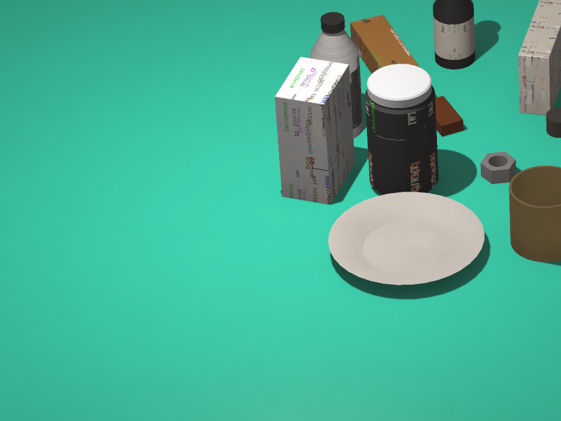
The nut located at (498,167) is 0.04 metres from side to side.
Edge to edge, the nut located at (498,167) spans 0.04 metres.
